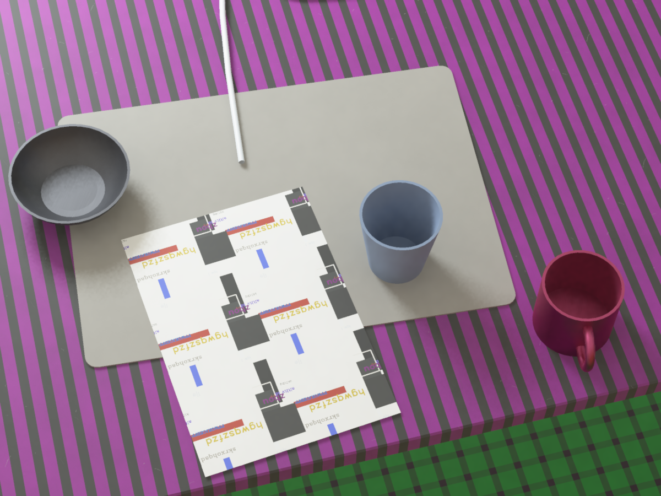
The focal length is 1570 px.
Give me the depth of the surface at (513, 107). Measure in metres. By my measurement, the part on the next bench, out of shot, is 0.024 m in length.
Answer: about 1.83 m
